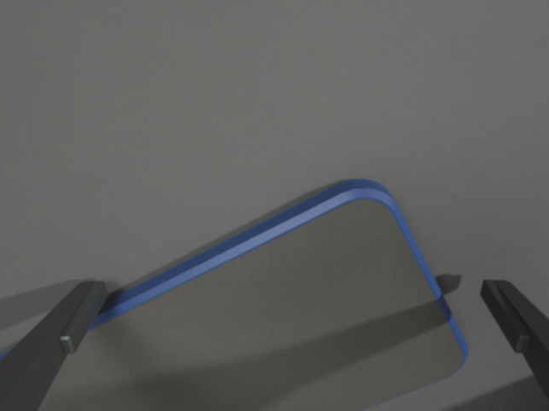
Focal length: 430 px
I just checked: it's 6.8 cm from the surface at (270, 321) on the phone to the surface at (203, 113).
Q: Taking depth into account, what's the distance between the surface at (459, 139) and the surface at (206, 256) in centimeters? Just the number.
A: 8.1
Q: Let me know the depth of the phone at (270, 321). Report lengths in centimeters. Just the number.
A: 13.8
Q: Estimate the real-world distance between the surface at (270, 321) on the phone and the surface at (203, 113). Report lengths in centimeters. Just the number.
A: 6.8
